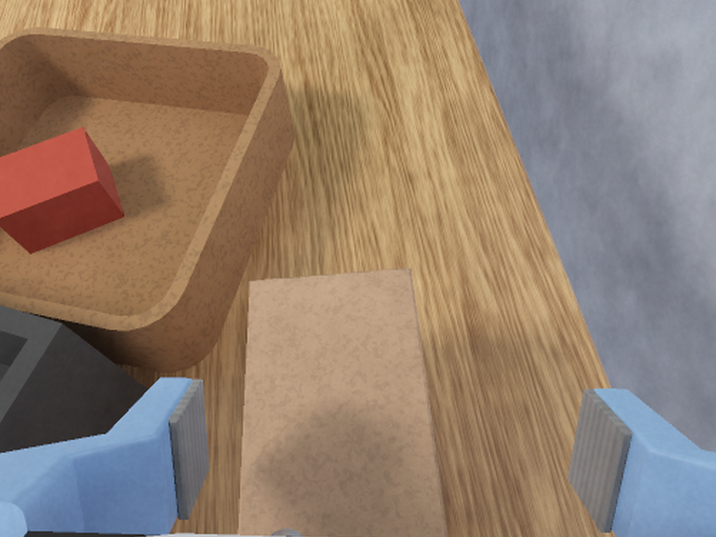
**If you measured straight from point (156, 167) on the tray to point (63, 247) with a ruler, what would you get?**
6.3 centimeters.

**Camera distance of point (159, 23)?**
34.5 centimeters.

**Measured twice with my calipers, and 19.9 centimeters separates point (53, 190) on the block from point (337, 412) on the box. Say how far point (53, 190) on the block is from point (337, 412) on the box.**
19.9 centimeters.

